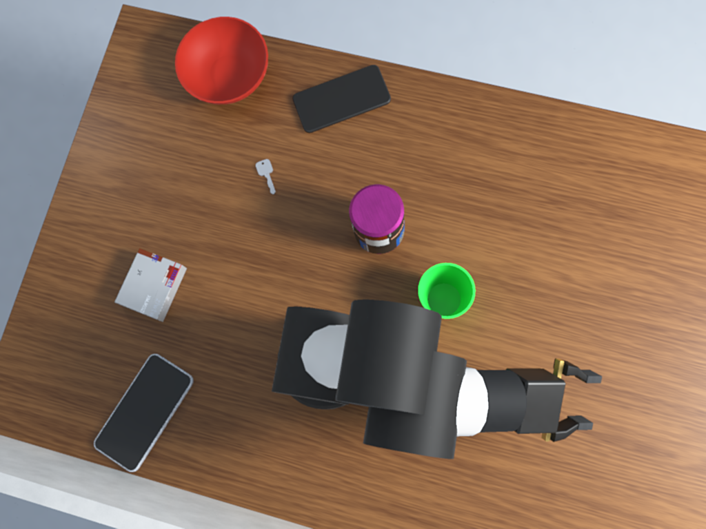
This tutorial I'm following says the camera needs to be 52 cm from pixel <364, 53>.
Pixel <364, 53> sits 194 cm from the camera.
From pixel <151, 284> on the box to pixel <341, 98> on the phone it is 40 cm.
